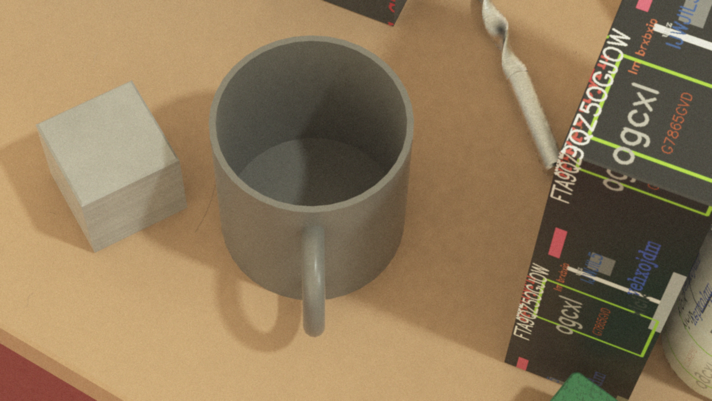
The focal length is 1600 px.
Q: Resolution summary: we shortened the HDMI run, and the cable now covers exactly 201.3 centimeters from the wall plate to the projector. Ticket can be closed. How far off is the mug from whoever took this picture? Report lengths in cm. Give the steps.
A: Physical size ≈ 8.8 cm
Opposite edges: (218, 198), (409, 173)
Size in pixels = sqrt((409 - 218)^2 + (198 - 173)^2) = 193 px
Distance from the camera = focal length * physical size / size in pixels = 1600 * 8.8 / 193 = 73.0 cm
